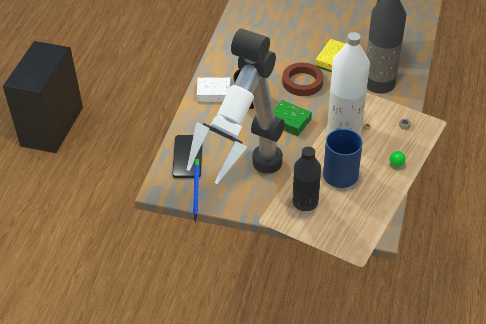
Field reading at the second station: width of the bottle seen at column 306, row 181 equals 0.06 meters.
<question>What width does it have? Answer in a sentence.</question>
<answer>The physical width of the bottle seen at column 306, row 181 comes out to 0.06 meters.</answer>
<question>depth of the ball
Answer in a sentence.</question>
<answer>The distance from the camera to the ball is 2.09 meters.</answer>
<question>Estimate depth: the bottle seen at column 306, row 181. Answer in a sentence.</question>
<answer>Relative to the camera, the bottle seen at column 306, row 181 sits at a depth of 1.93 meters.</answer>
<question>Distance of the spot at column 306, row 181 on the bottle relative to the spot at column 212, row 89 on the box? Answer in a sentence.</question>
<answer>Measured in 3D, the distance from the spot at column 212, row 89 on the box to the spot at column 306, row 181 on the bottle is 0.47 meters.</answer>
